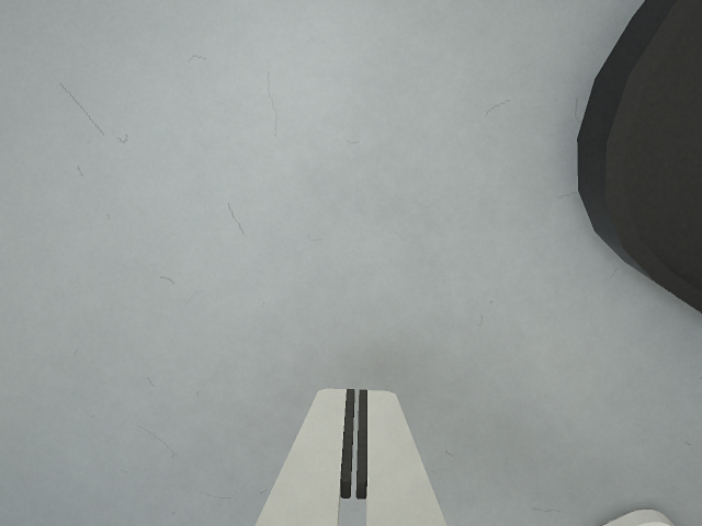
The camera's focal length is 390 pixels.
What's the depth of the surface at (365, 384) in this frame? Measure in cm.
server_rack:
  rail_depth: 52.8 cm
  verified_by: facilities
13.7
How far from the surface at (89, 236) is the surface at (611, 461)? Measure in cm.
20
